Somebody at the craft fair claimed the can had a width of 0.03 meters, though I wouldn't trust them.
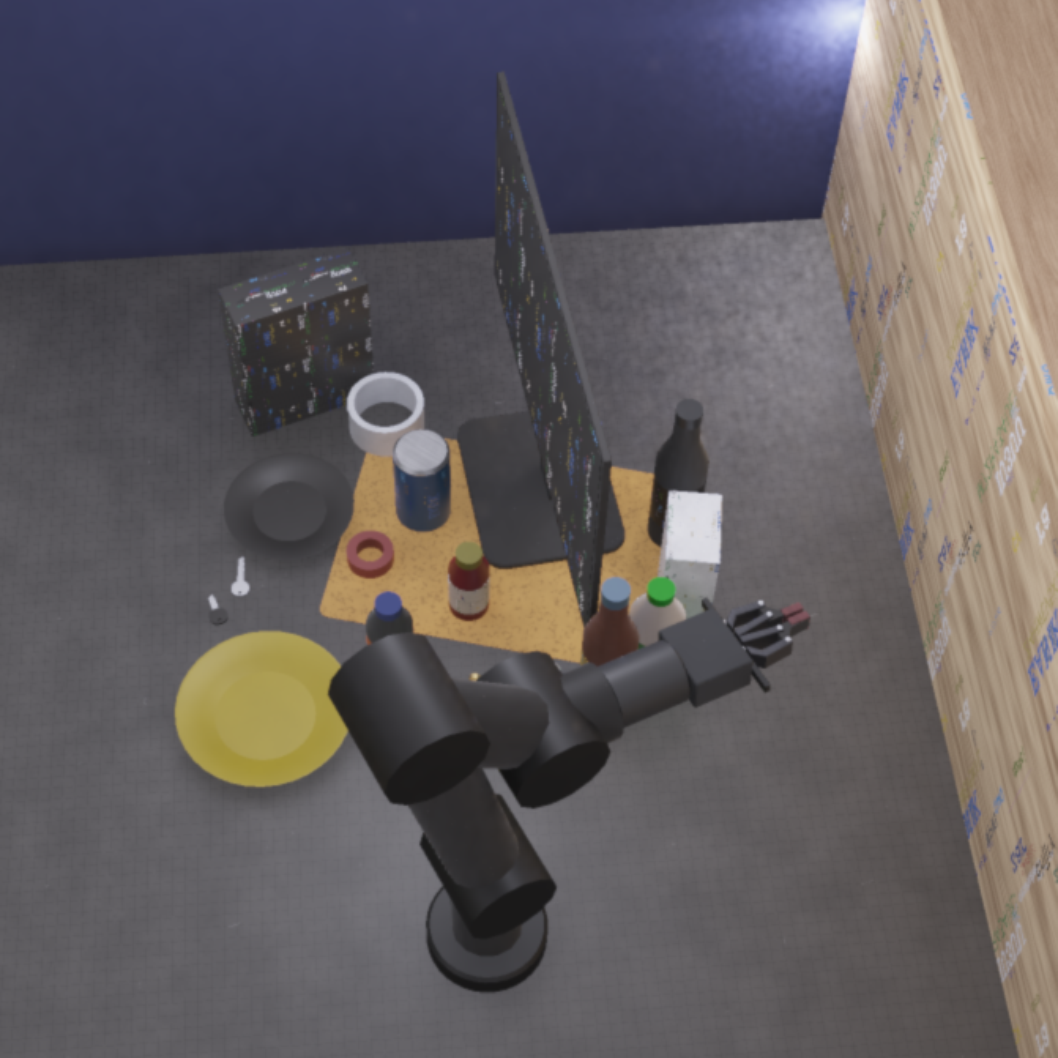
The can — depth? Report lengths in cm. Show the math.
Physical size: about 6.3 cm
Edge pixels: (394, 480), (450, 480)
Size in pixels = 450 - 394 = 56 px
Focal length: about 2030 px
Distance = focal length * physical size / size in pixels = 2030 * 6.3 / 56 = 228.4 cm
